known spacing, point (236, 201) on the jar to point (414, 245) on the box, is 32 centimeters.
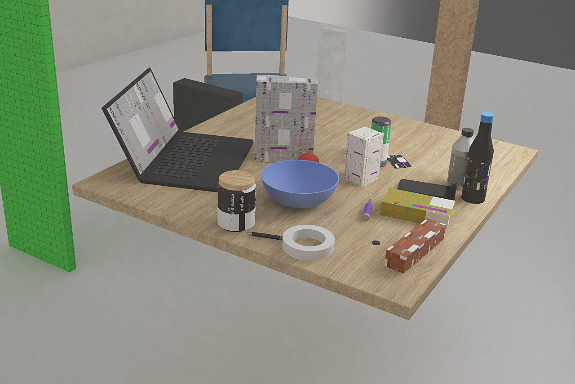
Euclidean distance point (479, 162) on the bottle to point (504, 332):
89 centimeters
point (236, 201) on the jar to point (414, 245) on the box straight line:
32 centimeters
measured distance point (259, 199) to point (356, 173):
22 centimeters
